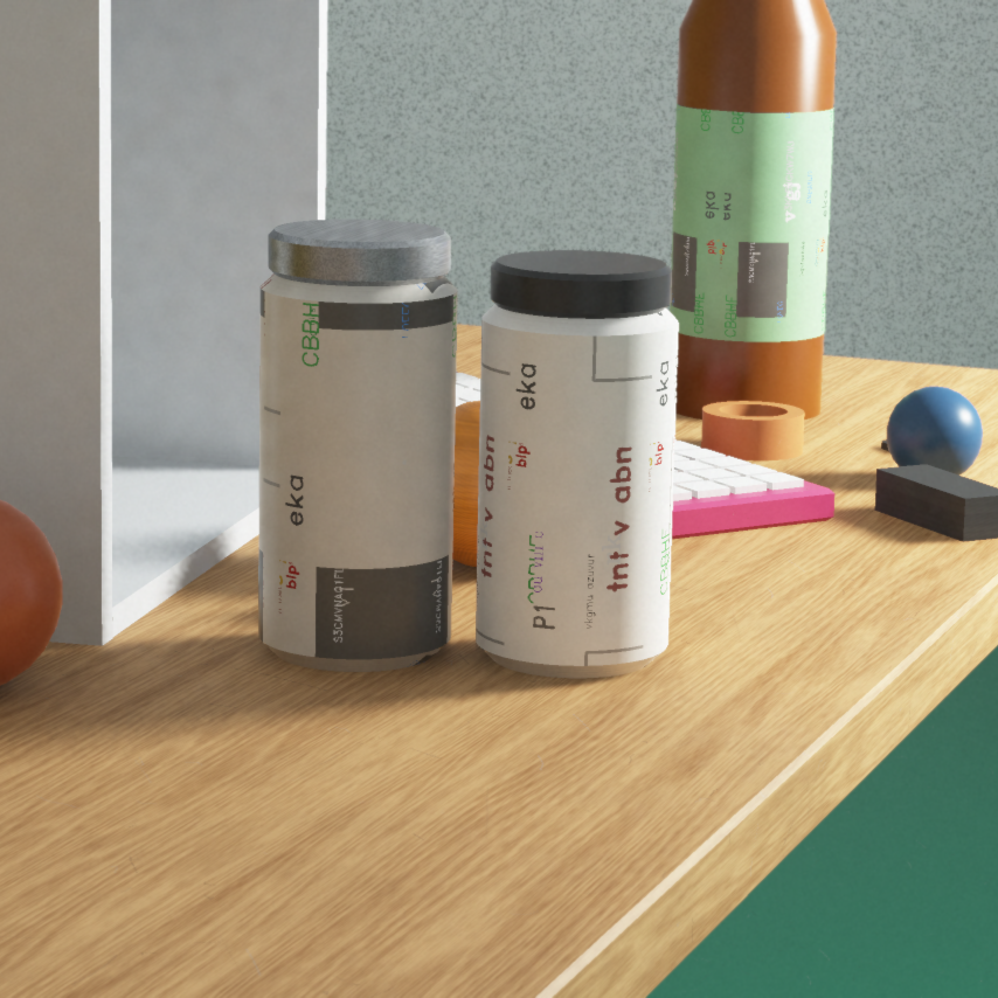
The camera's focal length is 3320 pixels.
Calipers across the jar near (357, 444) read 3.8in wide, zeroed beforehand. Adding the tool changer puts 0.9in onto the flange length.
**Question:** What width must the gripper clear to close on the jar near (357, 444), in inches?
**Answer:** 3.8in.

